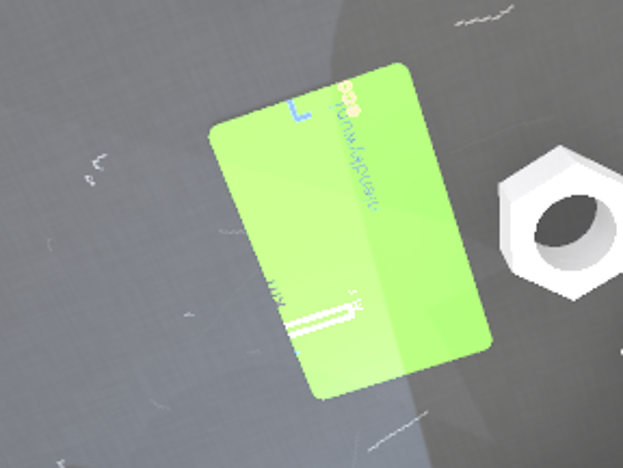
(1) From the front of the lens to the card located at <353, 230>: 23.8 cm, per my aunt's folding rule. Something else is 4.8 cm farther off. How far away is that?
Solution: 28.6 cm.
